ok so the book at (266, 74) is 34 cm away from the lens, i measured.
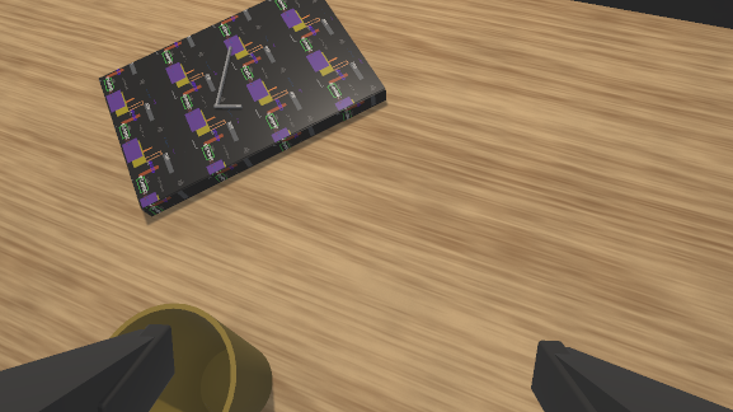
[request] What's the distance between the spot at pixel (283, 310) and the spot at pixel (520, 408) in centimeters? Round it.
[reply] 15 cm
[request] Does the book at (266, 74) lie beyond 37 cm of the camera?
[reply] nope
